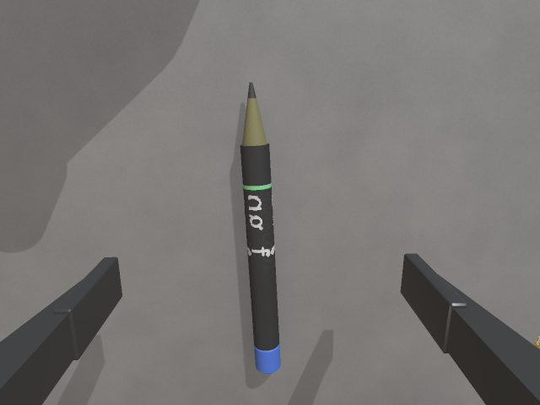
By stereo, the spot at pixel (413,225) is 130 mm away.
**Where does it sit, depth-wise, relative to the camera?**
130 mm.

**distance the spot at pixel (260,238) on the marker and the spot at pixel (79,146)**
Around 65 mm.

